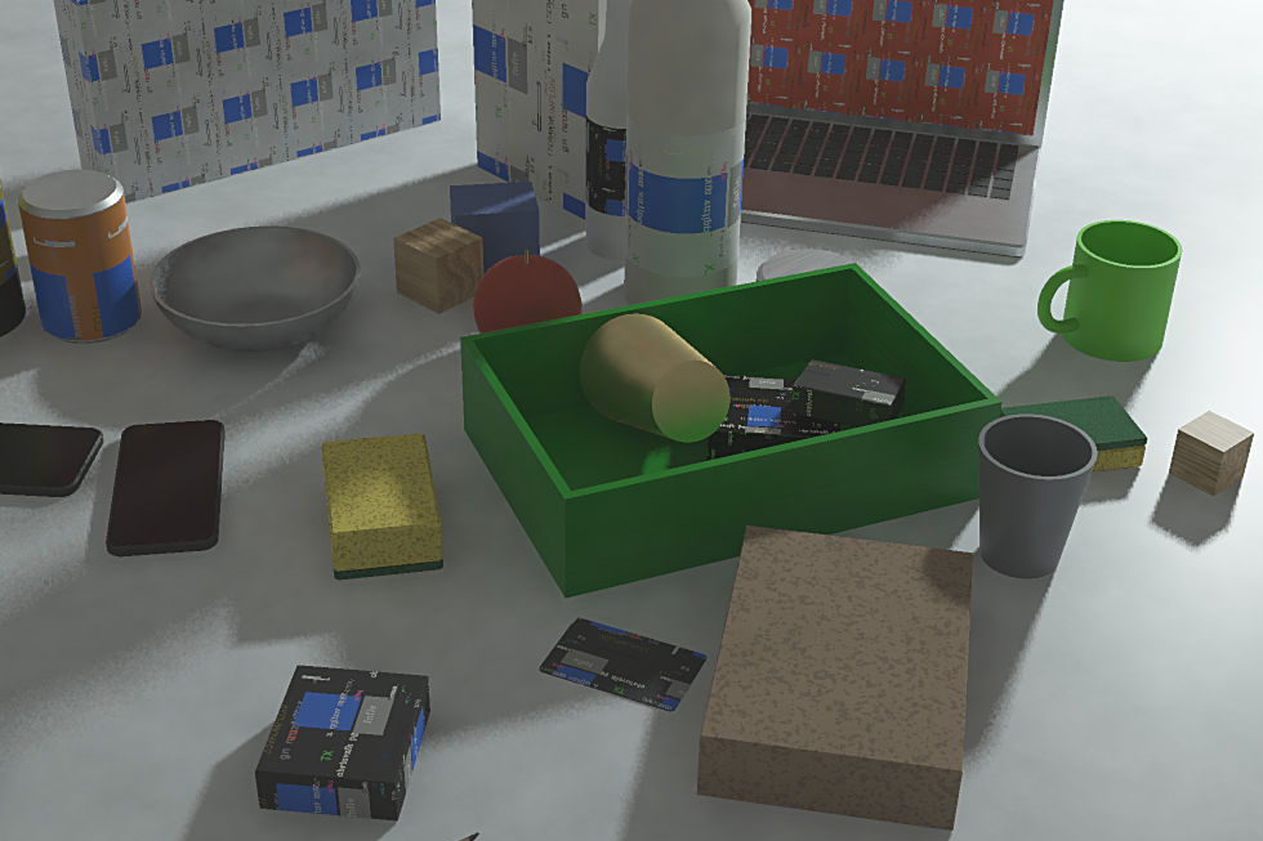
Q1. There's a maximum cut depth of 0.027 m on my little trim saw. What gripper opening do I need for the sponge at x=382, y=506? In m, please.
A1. Probably around 0.067 m.

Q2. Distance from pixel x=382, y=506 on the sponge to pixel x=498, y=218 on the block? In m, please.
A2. They're about 0.371 m apart.

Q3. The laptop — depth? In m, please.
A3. 1.675 m from the camera.

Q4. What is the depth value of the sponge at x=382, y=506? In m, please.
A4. Around 1.143 m.

